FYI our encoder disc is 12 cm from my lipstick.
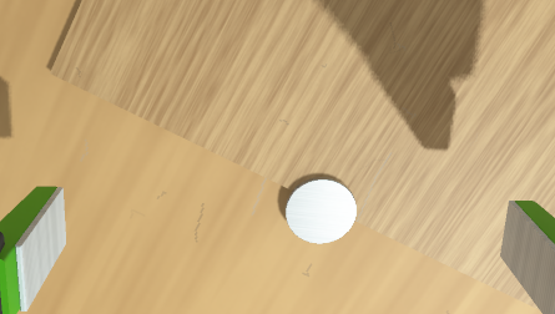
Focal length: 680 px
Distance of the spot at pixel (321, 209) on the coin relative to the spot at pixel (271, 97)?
3.6 cm
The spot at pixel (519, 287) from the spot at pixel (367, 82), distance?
8.2 cm
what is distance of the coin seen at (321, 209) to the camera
19.6 cm
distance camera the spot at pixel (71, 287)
20.6 cm
